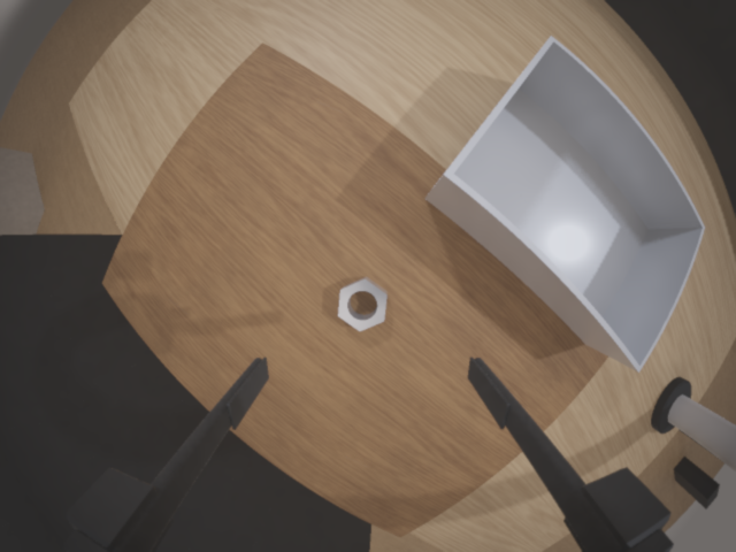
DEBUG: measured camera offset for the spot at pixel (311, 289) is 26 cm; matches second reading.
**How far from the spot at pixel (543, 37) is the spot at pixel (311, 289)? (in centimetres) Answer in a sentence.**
I get 38.4 cm.

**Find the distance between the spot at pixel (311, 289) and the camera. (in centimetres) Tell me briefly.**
From what you told me, 26 cm.

